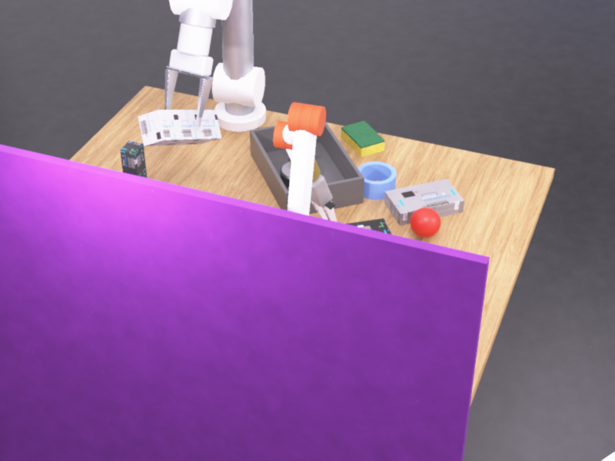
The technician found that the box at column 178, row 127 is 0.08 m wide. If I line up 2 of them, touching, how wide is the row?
0.16 m
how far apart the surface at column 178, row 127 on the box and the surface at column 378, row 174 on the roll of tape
0.56 m
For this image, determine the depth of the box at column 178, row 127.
2.45 m
